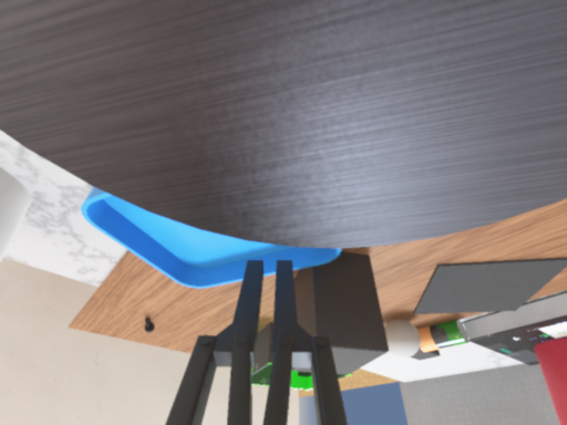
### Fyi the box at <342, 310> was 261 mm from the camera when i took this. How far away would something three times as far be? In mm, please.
783

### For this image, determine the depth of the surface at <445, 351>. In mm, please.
571

